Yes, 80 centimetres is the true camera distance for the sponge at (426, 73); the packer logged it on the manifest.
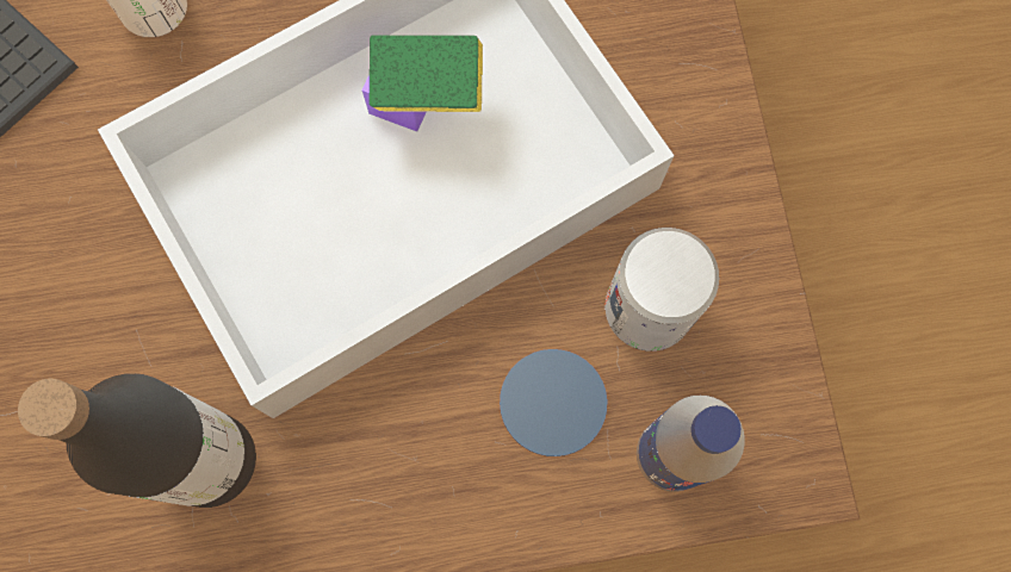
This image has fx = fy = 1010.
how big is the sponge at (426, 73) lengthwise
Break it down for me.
Distance = 80.0 cm (your figure)
Edge pixels: (370, 72), (482, 74)
Size in the image = √((482 - 370)² + (74 - 72)²) = 112 px
Real size = distance × size in the image / focal length = 80.0 × 112 / 1010 = 8.9 cm
